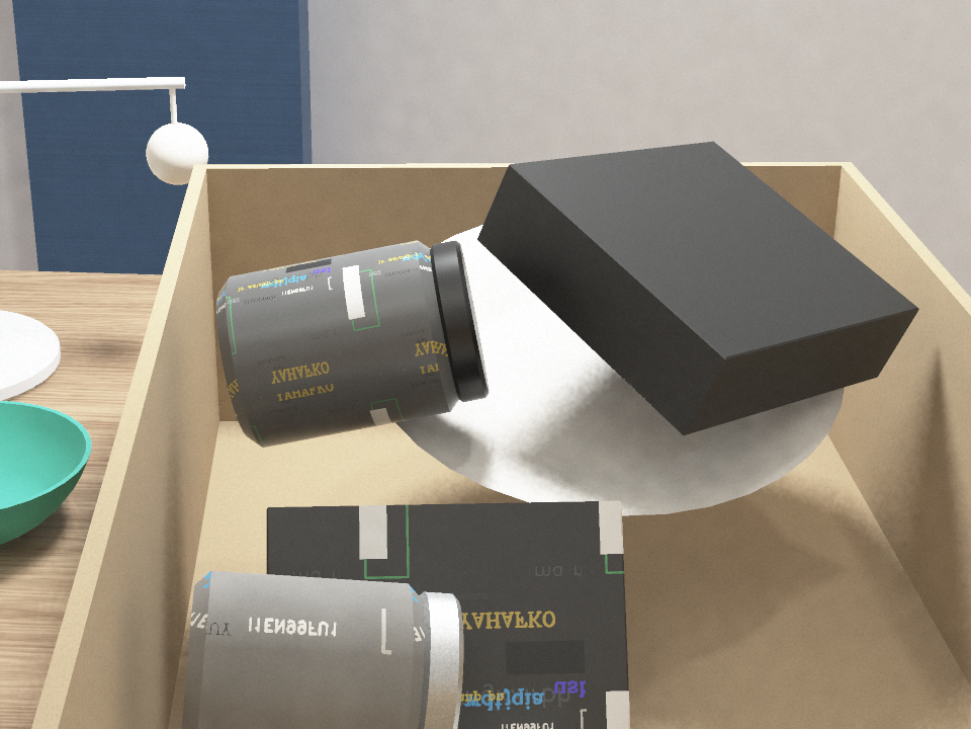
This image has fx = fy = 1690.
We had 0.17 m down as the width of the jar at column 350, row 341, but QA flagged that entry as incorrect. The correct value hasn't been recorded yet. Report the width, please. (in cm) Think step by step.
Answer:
Depth ≈ 80.6 cm
Endpoints: (333, 256), (366, 427)
Size in pixels = sqrt((366 - 333)^2 + (427 - 256)^2) = 174 px
True size = depth * size in pixels / focal length = 80.6 * 174 / 1690 = 8.3 cm
